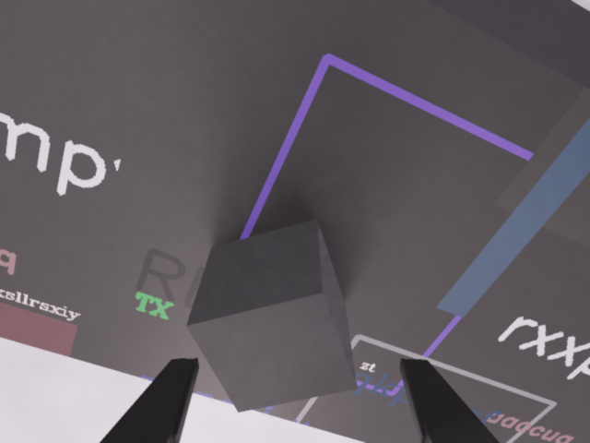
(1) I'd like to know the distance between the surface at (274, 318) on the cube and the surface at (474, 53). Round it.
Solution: ~12 centimeters.
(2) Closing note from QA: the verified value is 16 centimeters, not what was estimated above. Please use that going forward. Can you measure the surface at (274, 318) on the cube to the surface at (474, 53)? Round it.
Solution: 16 centimeters.
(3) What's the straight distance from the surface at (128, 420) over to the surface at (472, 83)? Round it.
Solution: ~22 centimeters.
